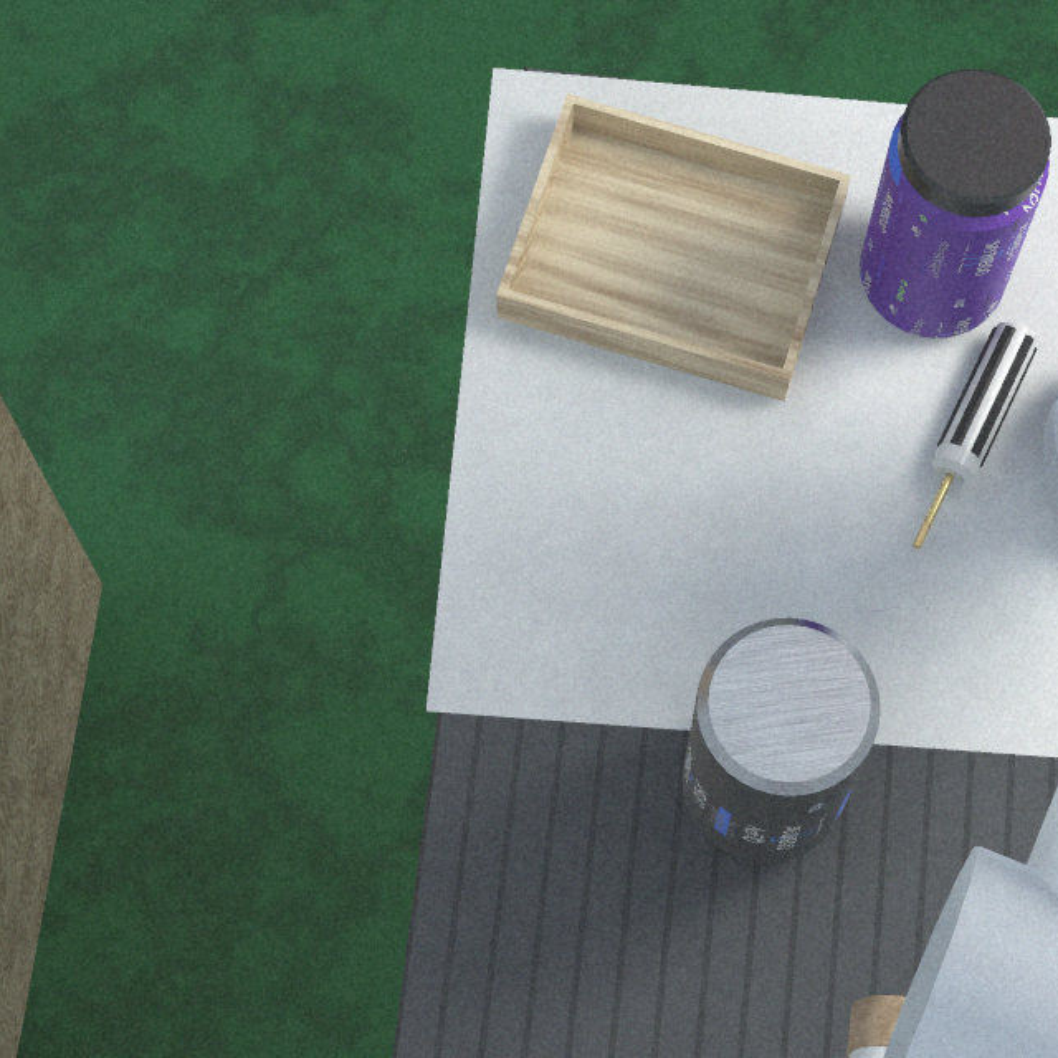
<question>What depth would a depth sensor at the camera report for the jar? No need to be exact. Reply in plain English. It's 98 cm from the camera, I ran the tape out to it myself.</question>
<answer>98 cm from the camera.</answer>
